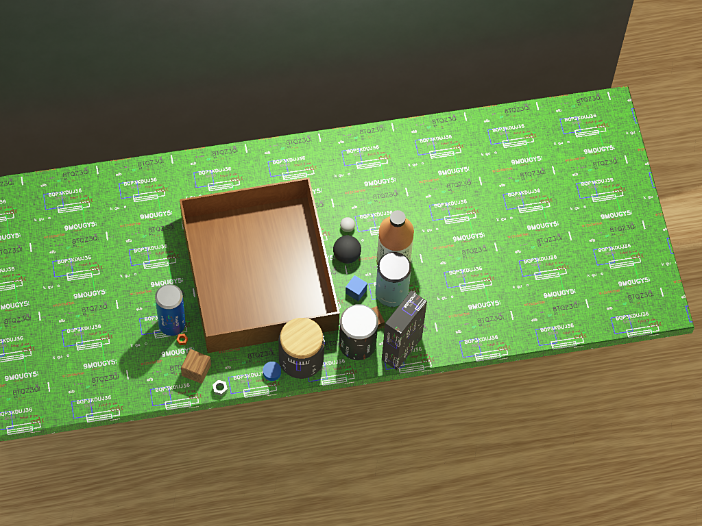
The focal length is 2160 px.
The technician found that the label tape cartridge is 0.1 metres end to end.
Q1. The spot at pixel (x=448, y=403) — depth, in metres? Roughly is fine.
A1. 5.1

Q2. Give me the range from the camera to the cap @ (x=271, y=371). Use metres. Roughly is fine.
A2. 4.2

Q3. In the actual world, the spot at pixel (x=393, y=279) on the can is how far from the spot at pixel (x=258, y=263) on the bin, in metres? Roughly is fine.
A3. 0.3

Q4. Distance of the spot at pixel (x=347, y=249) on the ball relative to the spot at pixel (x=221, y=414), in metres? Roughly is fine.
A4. 0.9

